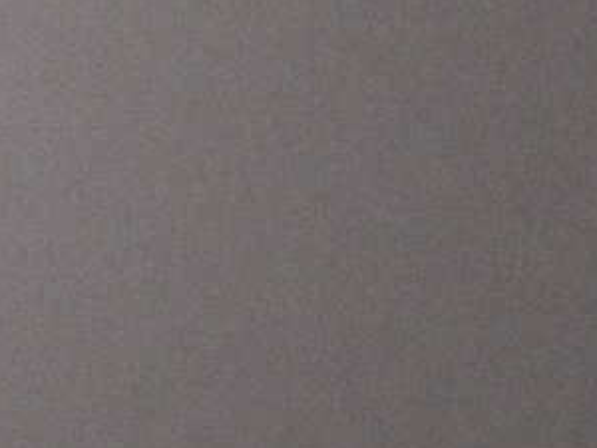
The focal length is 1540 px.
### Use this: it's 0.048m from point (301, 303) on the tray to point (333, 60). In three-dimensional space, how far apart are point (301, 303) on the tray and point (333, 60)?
0.048m

